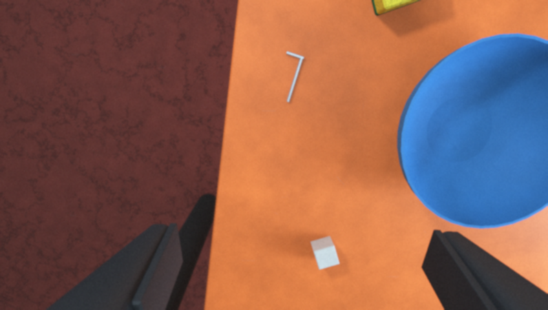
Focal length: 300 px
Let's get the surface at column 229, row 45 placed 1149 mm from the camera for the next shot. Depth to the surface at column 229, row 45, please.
1129 mm

